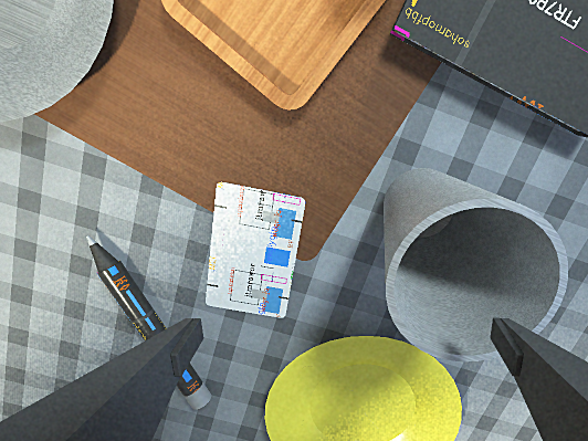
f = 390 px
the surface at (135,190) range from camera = 25 centimetres
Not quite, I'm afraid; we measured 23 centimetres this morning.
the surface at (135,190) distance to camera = 23 centimetres
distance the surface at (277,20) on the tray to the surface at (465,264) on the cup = 14 centimetres
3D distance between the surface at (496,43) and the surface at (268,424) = 25 centimetres
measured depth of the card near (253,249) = 23 centimetres
